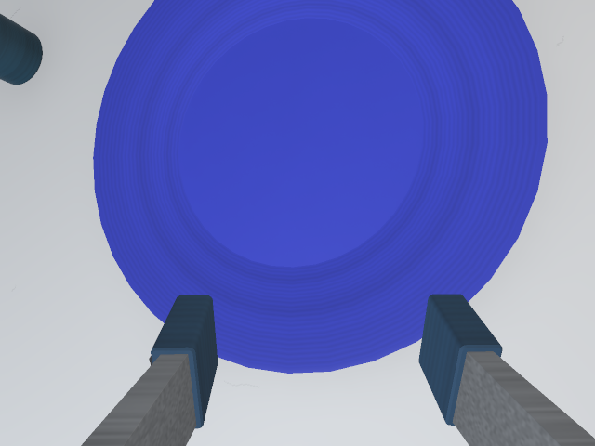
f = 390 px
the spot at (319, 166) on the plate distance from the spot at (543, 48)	131 mm
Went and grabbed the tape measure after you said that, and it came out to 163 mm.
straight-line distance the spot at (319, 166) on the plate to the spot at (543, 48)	163 mm
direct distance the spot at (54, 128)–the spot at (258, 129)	211 mm
